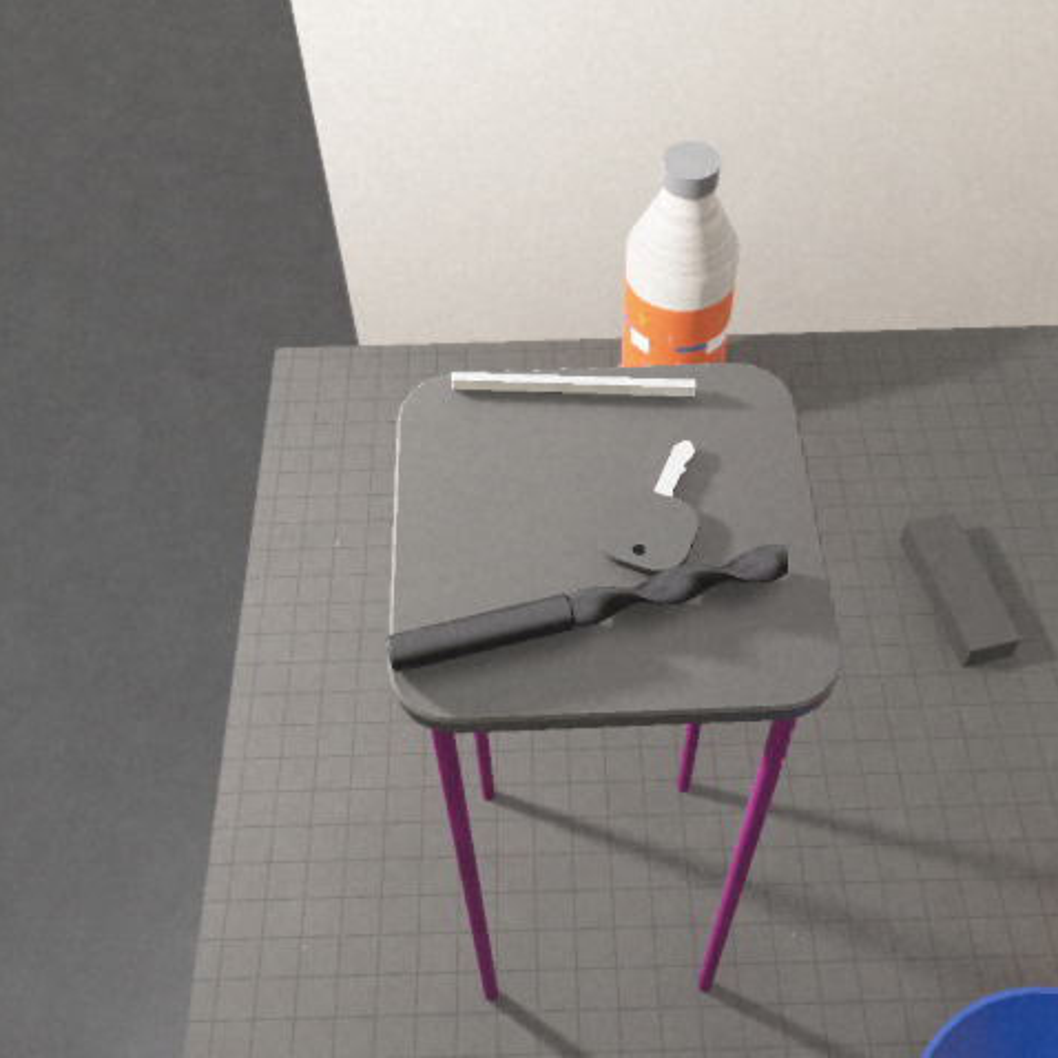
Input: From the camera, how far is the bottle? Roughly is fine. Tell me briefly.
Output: Depth: 68 centimeters.
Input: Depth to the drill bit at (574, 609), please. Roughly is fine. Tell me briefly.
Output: I'd say 36 centimeters.
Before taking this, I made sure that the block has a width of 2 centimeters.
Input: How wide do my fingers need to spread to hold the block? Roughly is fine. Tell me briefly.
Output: 2 centimeters wide.
